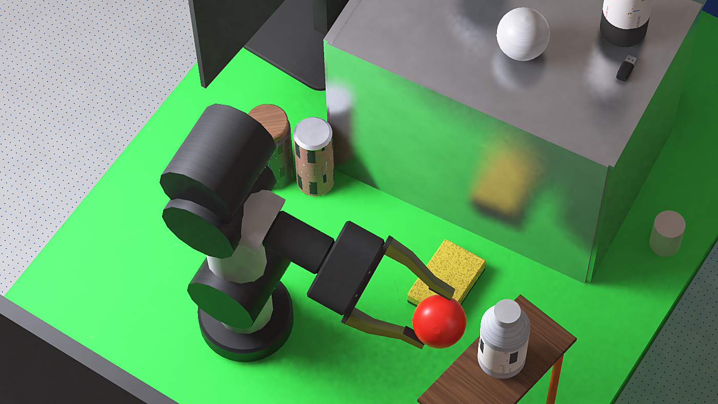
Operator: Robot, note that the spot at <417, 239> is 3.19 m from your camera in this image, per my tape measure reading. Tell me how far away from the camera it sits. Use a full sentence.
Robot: In camera coordinates, the spot at <417, 239> has a depth of 3.19 m.
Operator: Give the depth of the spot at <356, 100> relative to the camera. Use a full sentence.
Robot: Measured from the camera, the spot at <356, 100> is 3.03 m away.
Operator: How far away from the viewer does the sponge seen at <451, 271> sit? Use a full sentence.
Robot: Relative to the camera, the sponge seen at <451, 271> sits at a depth of 3.13 m.
